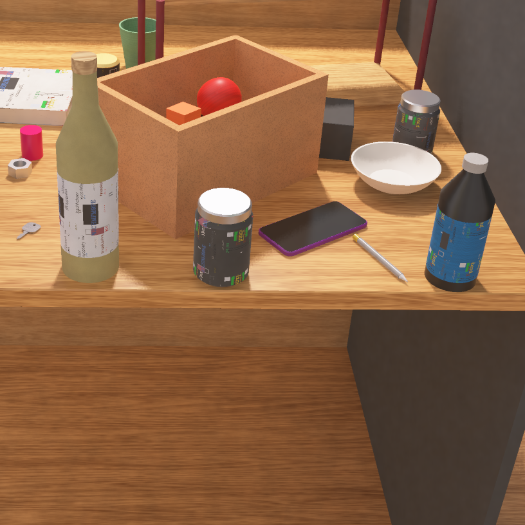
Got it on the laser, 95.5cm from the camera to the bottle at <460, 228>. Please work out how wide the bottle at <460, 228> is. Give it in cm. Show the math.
Depth ≈ 95.5 cm, as given
Endpoints: (436, 216), (488, 228)
Apparent size = sqrt((488 - 436)^2 + (228 - 216)^2) = 53 px
Focal length ≈ 930 px
Real size = depth * apparent size / focal length = 95.5 * 53 / 930 = 5.4 cm
